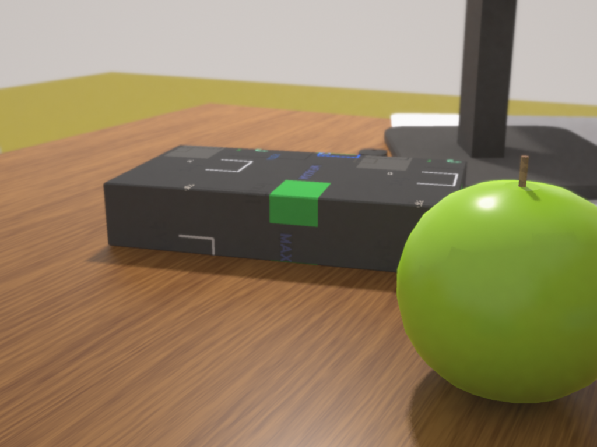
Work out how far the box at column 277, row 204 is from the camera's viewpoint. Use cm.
Approximately 38.3cm.

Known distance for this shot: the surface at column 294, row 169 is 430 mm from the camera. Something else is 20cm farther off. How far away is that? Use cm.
63cm.

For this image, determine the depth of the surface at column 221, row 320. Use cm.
Approximately 32.3cm.

